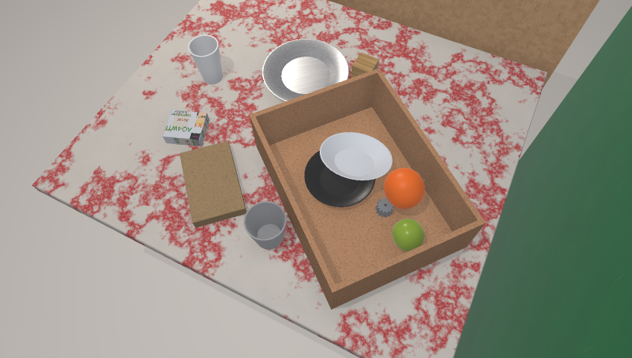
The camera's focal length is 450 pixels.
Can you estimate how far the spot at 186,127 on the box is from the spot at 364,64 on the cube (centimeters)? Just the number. 44.1
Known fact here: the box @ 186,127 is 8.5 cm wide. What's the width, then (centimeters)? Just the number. 8.5
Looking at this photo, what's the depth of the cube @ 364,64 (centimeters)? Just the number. 100.8
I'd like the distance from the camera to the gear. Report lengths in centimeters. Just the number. 85.8
